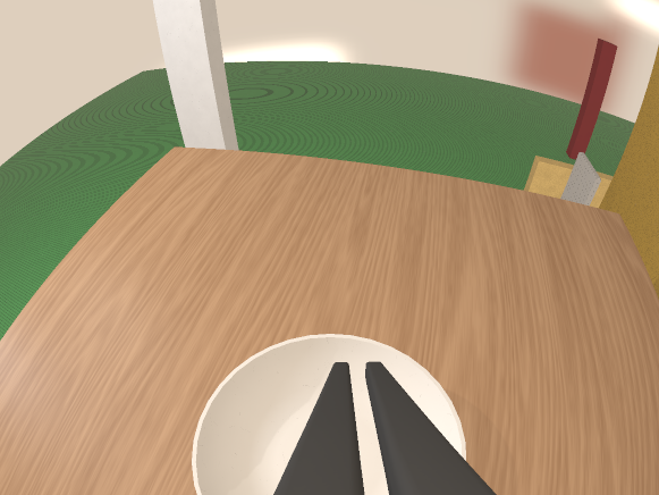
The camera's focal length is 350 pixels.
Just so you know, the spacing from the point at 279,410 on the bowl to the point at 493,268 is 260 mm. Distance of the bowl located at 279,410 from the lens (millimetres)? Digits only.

239

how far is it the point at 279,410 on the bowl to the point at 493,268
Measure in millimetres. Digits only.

260

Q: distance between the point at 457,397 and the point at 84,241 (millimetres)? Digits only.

476

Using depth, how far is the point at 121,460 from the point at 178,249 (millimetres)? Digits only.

240

